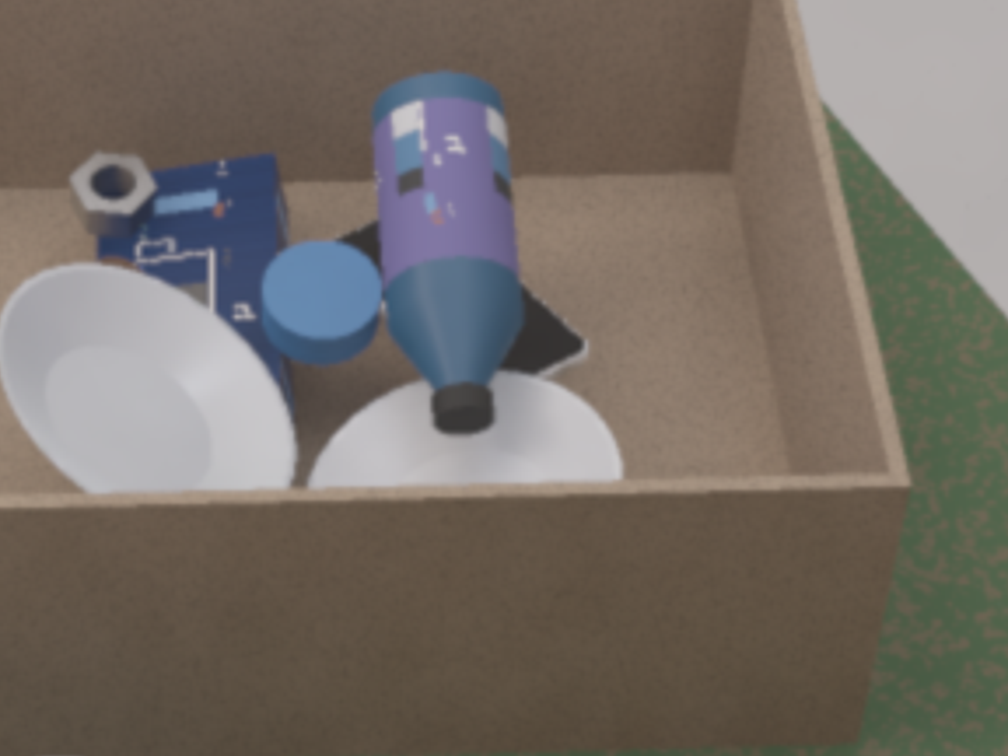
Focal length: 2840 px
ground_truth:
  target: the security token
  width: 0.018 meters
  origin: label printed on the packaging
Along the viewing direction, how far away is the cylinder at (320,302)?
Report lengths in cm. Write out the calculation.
Physical span ≈ 5.6 cm
Opposite edges: (264, 302), (379, 302)
Span in pixels = 379 - 264 = 115 px
Distance = focal length * physical span / span in pixels = 2840 * 5.6 / 115 = 138.3 cm
